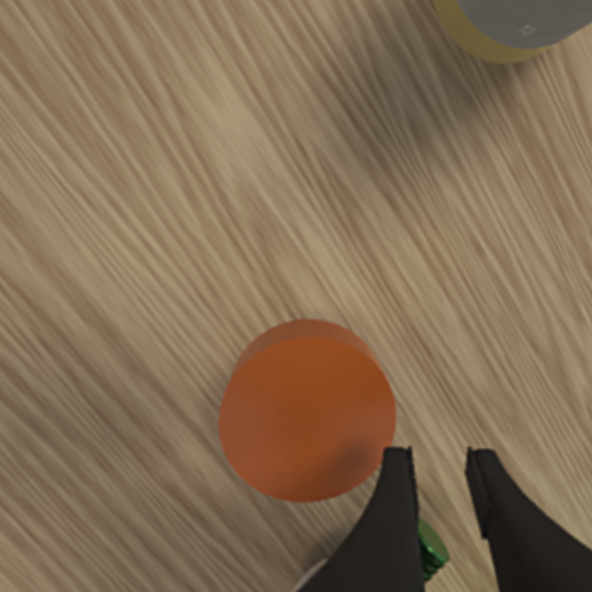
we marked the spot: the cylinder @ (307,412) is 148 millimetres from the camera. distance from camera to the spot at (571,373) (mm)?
169

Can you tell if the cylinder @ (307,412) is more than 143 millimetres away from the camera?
yes

